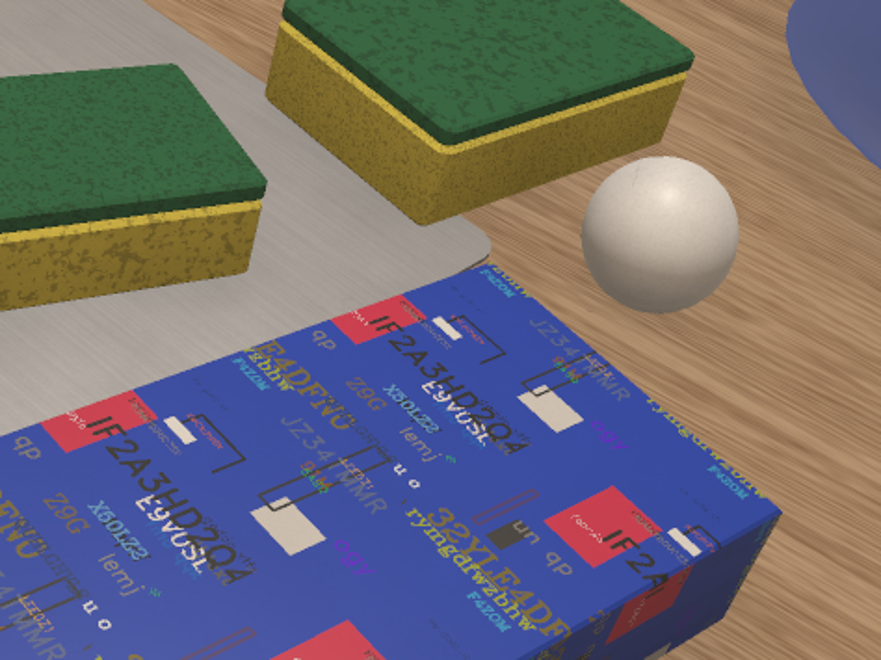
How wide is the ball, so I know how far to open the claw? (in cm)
4.1

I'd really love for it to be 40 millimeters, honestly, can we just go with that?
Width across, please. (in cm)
4.1

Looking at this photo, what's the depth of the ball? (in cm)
43.3

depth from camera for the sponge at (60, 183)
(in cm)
38.7

